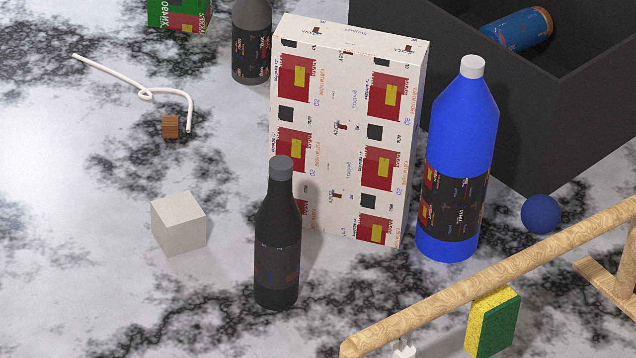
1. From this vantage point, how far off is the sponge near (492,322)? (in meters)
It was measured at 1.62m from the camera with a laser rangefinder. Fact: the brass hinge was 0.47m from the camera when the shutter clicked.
1.62m.
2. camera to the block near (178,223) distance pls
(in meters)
1.84m.
